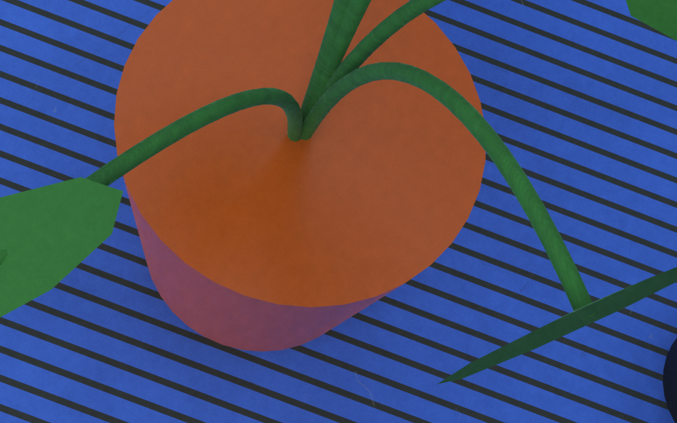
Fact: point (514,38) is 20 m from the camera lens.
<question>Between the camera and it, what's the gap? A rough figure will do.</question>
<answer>It looks closer to 0.66 m, so I'd double-check that 20 m.</answer>
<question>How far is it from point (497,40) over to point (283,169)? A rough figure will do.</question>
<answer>0.15 m</answer>
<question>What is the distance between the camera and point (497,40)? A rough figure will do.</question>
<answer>0.65 m</answer>
